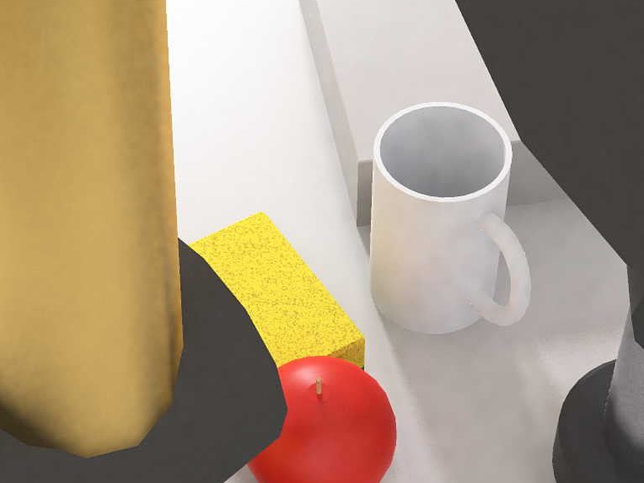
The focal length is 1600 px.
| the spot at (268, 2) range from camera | 102.3 cm. |
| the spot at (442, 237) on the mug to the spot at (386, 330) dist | 8.3 cm. |
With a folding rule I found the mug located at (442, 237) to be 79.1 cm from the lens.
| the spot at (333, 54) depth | 91.4 cm. |
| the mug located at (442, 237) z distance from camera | 79.1 cm. |
